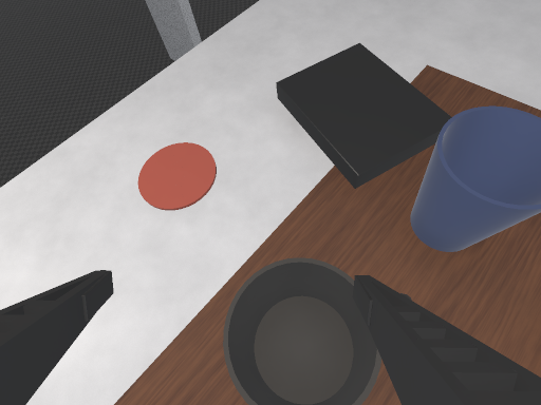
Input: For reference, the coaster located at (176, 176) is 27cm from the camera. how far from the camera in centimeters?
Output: 27cm
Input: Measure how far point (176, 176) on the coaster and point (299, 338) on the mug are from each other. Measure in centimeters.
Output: 16.5cm
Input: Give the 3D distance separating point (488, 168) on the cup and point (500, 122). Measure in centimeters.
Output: 3.4cm
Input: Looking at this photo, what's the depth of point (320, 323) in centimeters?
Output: 20cm
